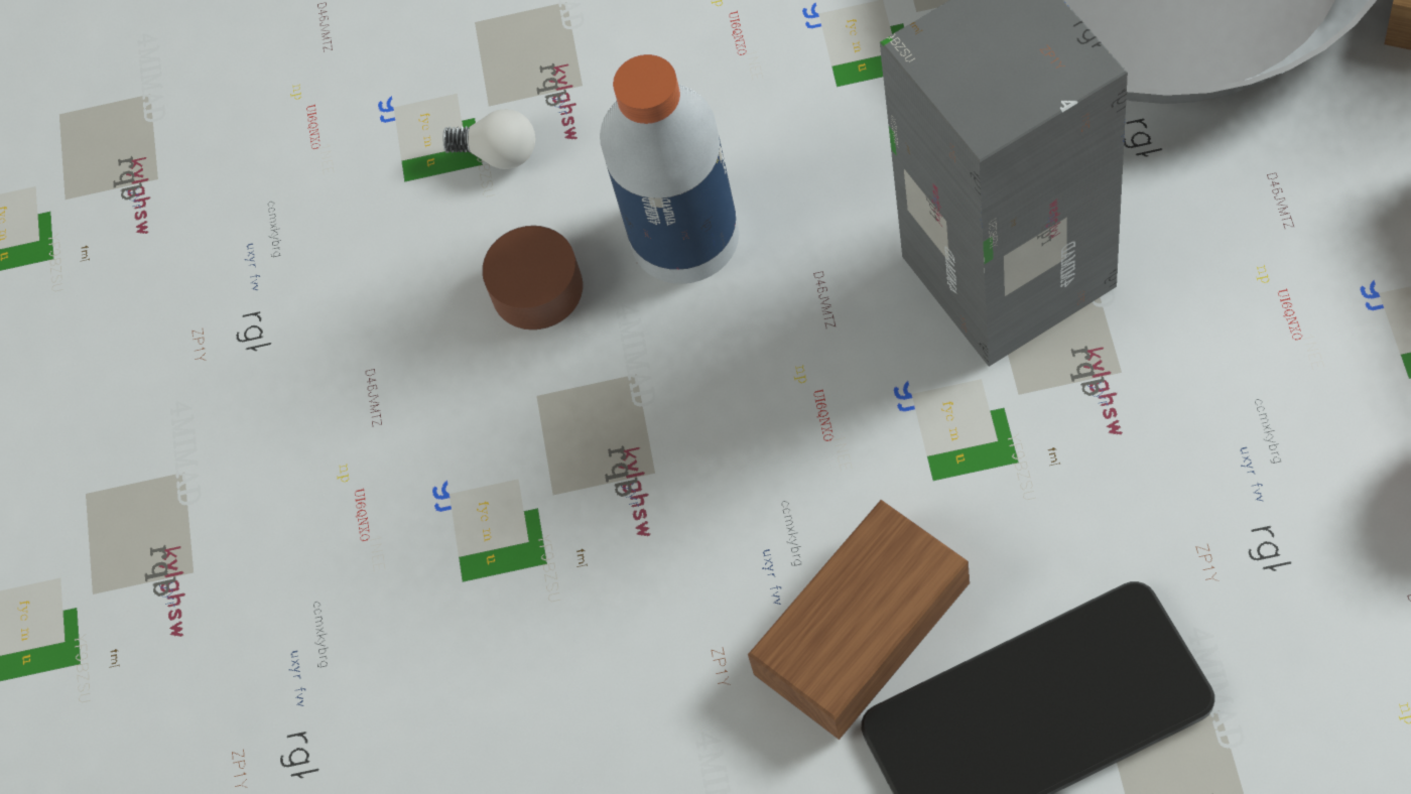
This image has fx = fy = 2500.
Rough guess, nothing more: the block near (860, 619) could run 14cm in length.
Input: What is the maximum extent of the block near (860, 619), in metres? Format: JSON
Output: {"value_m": 0.102}
